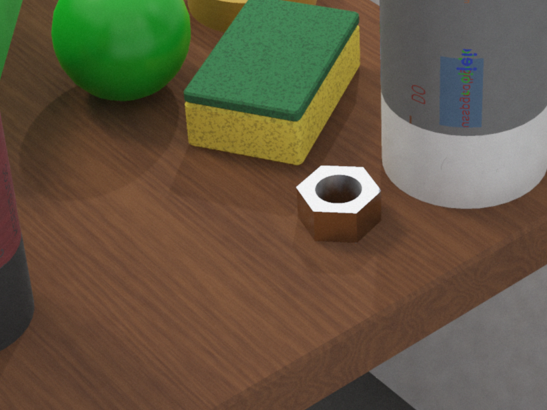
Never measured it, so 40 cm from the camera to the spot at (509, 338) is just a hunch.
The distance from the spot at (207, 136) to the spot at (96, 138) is 6 cm.
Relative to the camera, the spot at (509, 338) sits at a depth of 162 cm.
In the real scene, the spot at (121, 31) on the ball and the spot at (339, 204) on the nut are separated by 14 cm, point to point.
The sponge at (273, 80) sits 81 cm from the camera.
